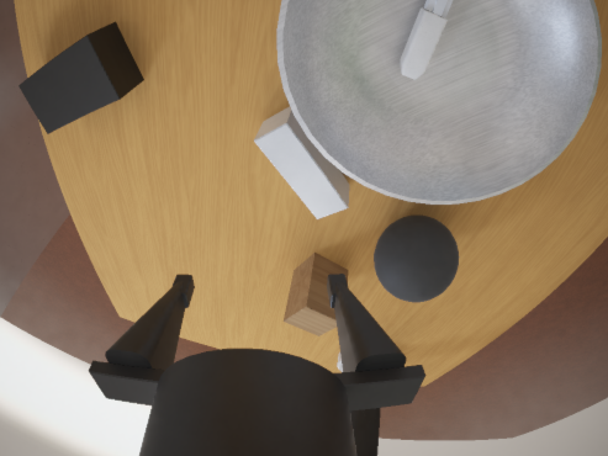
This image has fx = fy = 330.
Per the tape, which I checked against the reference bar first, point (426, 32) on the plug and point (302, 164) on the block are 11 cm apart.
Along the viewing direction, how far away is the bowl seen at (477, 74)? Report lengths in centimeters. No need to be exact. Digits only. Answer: 17
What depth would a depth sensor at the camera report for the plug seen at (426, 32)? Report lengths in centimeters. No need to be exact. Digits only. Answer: 15
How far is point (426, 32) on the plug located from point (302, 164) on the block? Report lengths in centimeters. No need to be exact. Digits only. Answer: 11
